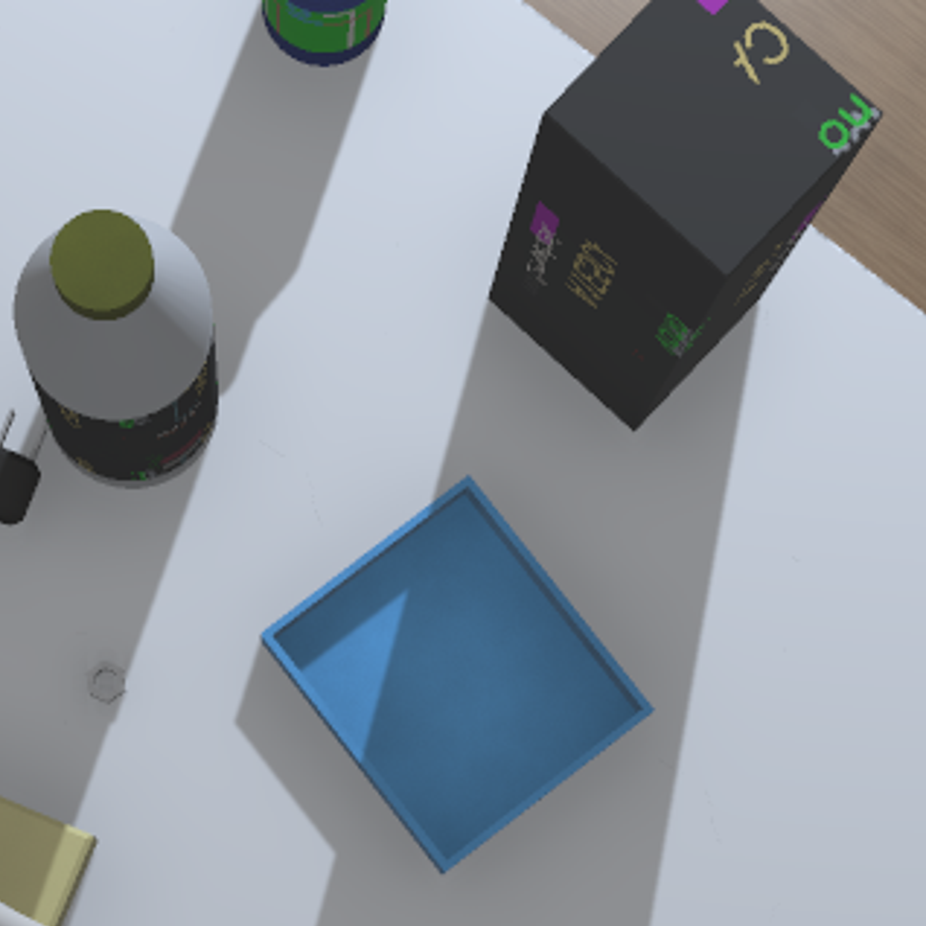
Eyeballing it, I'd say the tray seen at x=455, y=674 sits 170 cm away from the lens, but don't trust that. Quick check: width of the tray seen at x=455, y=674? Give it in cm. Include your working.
Depth ≈ 102.9 cm
Edge pixels: (351, 754), (561, 592)
Size in pixels = √((561 − 351)² + (754 − 592)²) = 265 px
Focal length ≈ 2940 px
Real size = depth × size in pixels / focal length = 102.9 × 265 / 2940 = 9.3 cm
